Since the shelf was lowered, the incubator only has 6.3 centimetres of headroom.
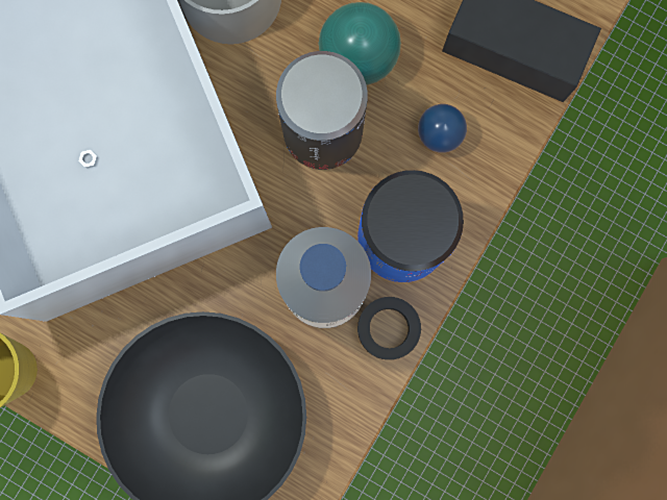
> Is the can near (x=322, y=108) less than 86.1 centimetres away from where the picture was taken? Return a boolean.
true
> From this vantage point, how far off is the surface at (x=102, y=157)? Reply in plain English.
Seen from the camera, the surface at (x=102, y=157) lies at a depth of 85.6 centimetres.
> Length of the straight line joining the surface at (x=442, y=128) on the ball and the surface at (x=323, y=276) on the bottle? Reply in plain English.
As the crow flies, the surface at (x=442, y=128) on the ball to the surface at (x=323, y=276) on the bottle is 21.8 centimetres.
